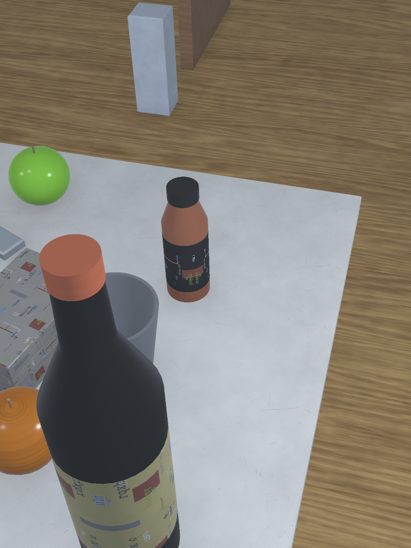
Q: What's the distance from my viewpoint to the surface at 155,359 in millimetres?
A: approximately 685 millimetres
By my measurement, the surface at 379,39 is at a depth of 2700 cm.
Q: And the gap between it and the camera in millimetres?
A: About 2700 millimetres, going by the photo. Is 2700 cm a typo?
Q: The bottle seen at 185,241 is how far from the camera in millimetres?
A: approximately 677 millimetres
